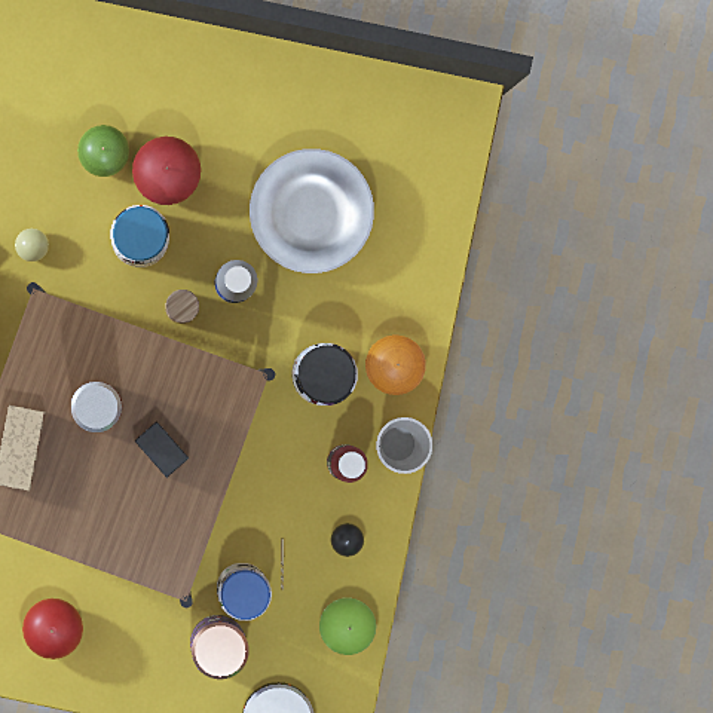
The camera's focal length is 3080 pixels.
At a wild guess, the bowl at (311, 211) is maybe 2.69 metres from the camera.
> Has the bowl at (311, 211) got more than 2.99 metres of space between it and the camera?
yes
